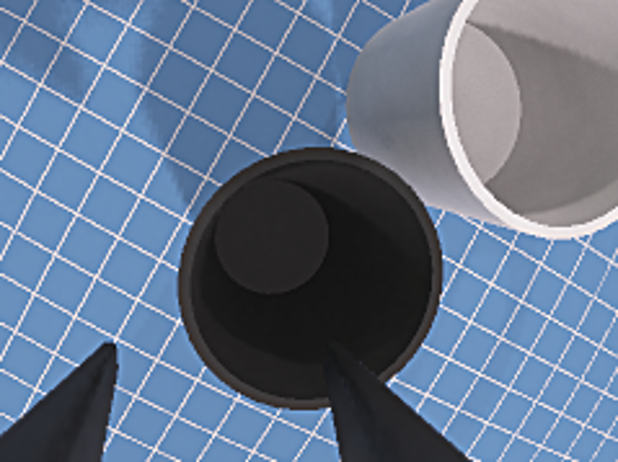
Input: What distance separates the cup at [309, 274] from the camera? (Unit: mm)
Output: 232 millimetres.
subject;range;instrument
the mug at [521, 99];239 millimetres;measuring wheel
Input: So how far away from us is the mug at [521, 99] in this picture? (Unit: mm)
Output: 239 millimetres.
